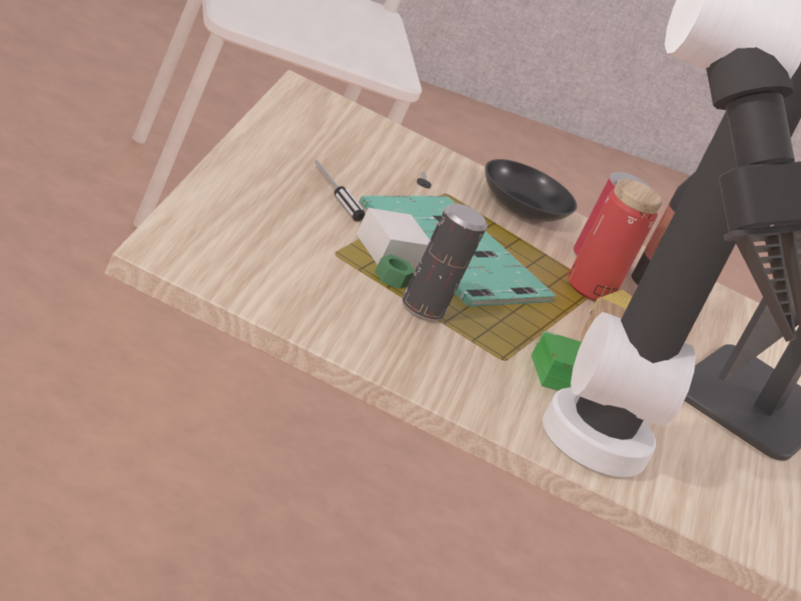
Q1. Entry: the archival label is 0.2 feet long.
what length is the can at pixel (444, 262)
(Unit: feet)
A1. 0.5

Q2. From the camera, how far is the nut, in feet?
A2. 8.3

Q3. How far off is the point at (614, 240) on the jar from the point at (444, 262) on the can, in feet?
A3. 1.1

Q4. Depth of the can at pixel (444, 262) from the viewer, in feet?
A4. 8.1

